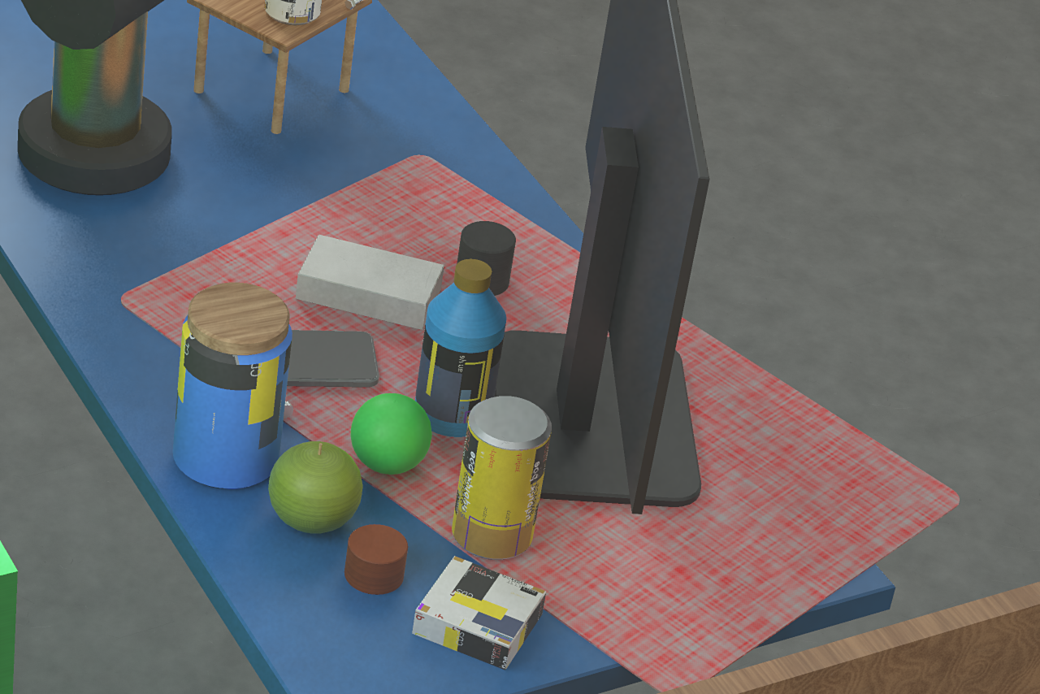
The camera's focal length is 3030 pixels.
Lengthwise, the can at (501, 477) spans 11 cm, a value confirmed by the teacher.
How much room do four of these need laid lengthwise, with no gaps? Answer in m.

0.44 metres

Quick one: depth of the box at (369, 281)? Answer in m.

about 2.19 metres

